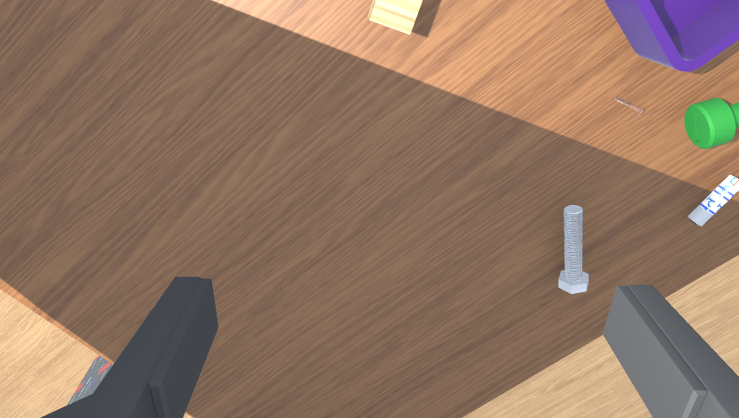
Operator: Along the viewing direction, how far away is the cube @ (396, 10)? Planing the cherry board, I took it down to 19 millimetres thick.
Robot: 350 millimetres
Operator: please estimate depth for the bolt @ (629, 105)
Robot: 417 millimetres
